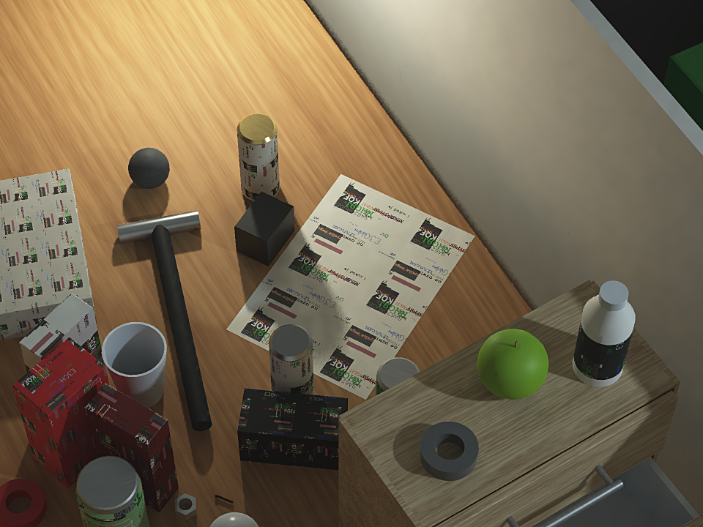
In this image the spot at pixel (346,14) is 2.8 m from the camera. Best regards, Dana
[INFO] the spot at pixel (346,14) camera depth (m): 2.8
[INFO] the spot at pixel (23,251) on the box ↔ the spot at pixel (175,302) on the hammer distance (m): 0.21
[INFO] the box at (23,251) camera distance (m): 2.35
